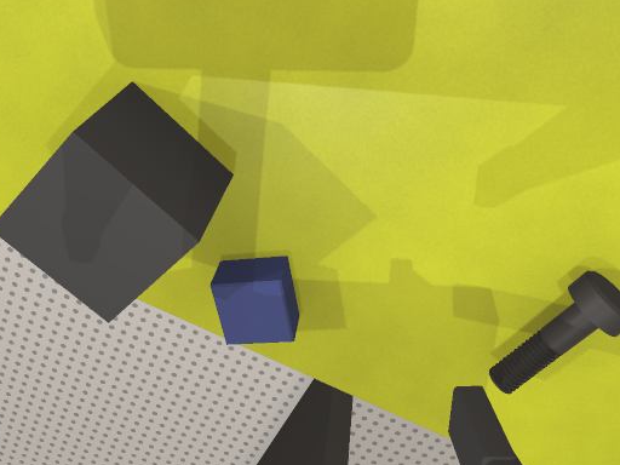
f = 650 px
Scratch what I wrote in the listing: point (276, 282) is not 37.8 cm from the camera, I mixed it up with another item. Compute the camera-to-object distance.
19.3 cm
